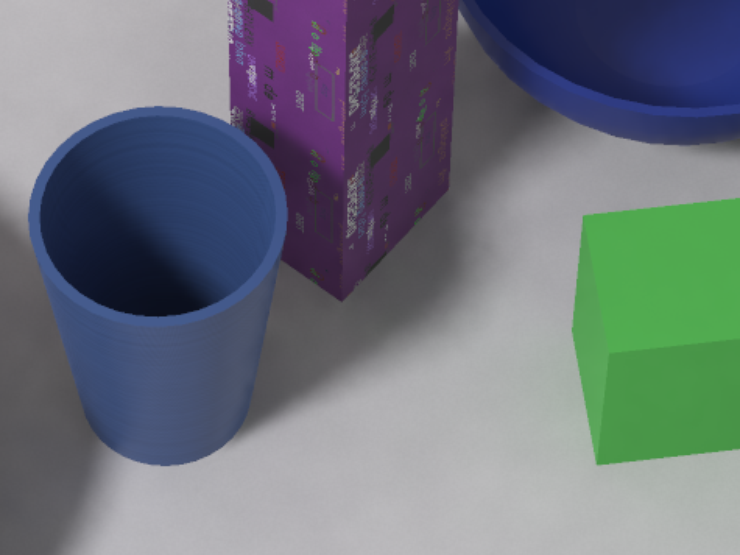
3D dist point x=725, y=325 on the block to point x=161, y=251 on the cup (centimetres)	16
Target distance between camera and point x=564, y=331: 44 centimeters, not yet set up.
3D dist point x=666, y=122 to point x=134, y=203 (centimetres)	15
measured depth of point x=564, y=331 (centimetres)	133
